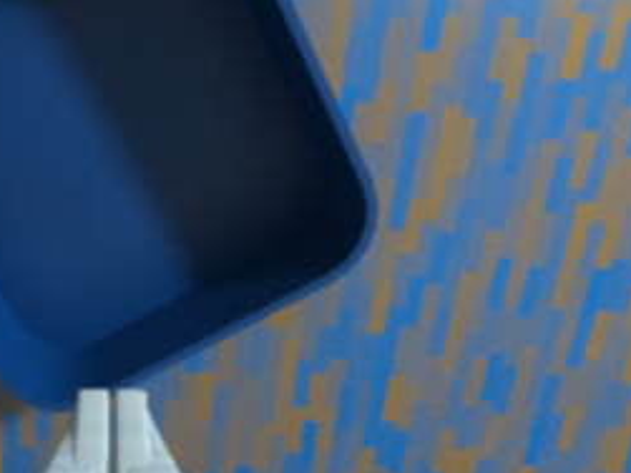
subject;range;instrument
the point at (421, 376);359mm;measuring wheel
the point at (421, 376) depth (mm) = 359
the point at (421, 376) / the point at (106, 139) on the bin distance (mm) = 202
